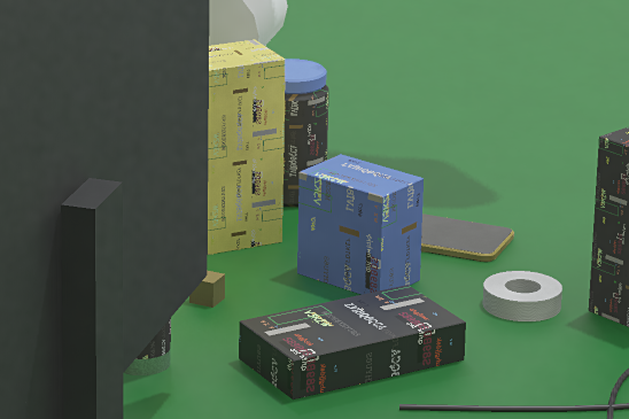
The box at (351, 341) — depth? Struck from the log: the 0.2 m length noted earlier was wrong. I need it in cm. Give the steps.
Physical size: about 18.3 cm
Opposite edges: (247, 364), (459, 318)
Apparent size = sqrt((459 - 247)^2 + (364 - 318)^2) = 217 px
Focal length: about 2720 px
Depth = focal length * physical size / apparent size = 2720 * 18.3 / 217 = 229.4 cm
